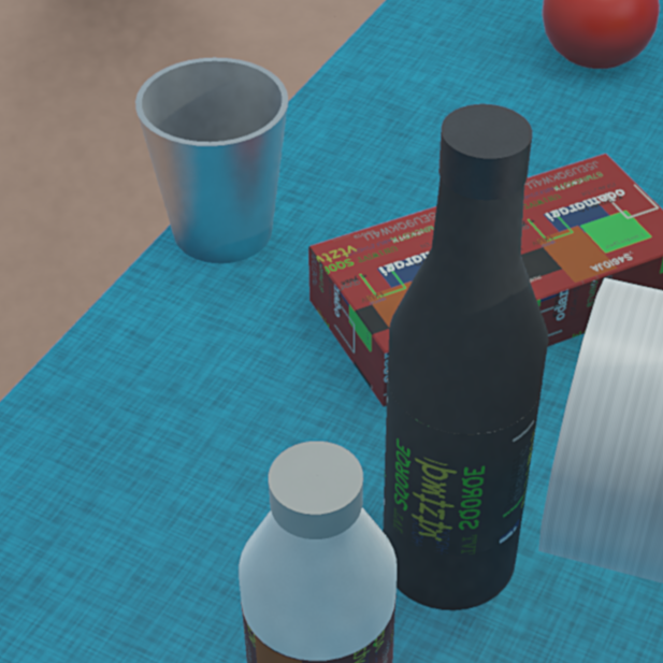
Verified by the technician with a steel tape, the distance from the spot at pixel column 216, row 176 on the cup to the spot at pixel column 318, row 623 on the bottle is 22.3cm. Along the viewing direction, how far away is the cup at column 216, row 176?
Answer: approximately 50.7cm
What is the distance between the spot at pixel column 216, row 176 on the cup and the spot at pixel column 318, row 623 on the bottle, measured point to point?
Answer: 22.3cm
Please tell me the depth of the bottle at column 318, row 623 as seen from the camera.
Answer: approximately 32.7cm
